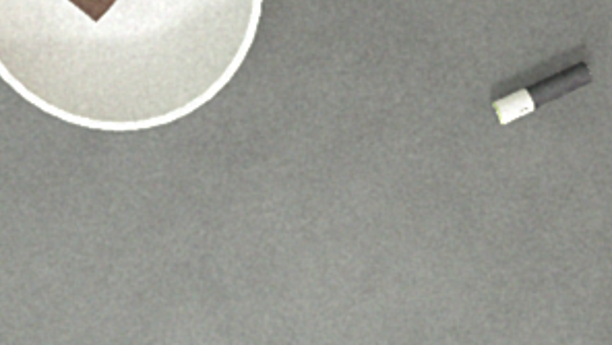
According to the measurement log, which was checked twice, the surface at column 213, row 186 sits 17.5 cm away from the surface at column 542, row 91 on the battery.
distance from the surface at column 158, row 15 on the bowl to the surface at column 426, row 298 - 21.3 cm
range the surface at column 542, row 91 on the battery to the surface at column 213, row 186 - 17.5 cm
